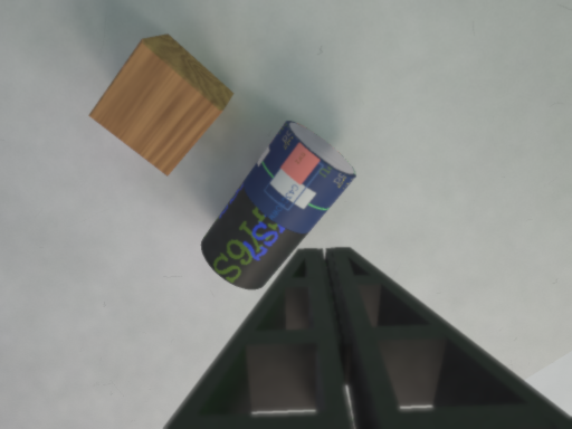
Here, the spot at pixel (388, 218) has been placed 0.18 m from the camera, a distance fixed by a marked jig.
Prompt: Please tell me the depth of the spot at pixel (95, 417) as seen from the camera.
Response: 0.24 m.

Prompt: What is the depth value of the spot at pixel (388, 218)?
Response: 0.18 m.

